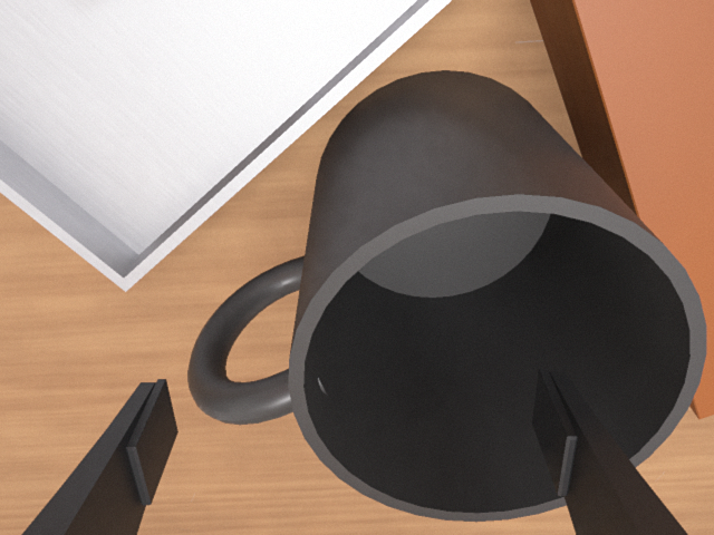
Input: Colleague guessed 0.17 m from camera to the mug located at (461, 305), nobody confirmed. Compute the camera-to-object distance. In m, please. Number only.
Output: 0.21
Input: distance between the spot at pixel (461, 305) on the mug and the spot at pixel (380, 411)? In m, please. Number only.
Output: 0.07
